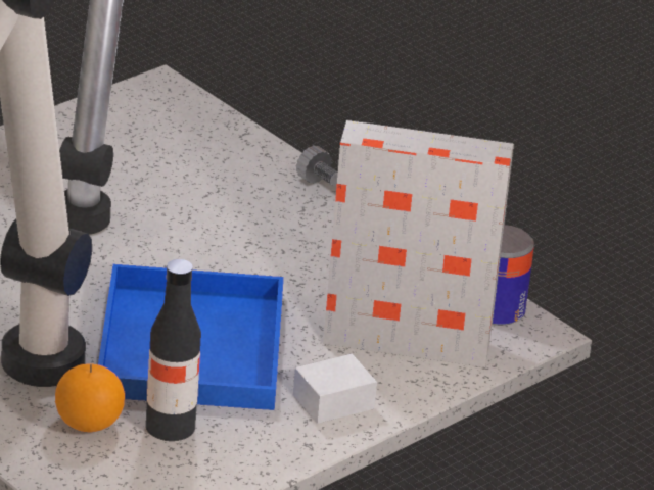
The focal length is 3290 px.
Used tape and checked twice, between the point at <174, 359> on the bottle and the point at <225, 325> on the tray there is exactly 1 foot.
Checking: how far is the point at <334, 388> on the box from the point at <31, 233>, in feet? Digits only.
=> 1.5
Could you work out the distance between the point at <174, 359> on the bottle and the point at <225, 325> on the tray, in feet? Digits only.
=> 1
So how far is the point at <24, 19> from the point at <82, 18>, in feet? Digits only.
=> 9.9
